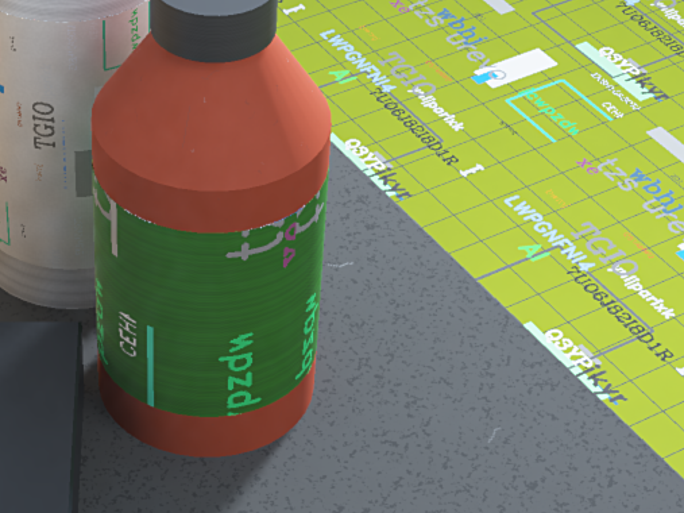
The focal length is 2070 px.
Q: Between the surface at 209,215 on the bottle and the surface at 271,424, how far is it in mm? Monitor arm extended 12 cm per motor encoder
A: 78 millimetres.
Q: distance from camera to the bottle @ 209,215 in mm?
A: 488 millimetres.
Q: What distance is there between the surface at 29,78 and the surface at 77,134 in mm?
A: 21 millimetres.
